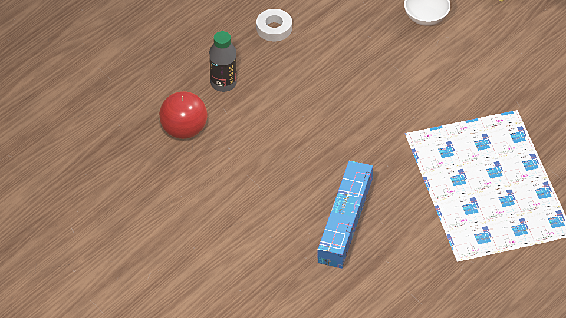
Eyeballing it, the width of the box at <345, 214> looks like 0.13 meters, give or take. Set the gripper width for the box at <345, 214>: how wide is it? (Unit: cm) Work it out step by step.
Depth ≈ 379.1 cm
Edges: (331, 209), (358, 218)
Span in the image = √((358 − 331)² + (218 − 209)²) = 28 px
Focal length ≈ 2250 px
Physical span = depth × span in the image ÷ focal length = 379.1 × 28 ÷ 2250 = 4.7 cm
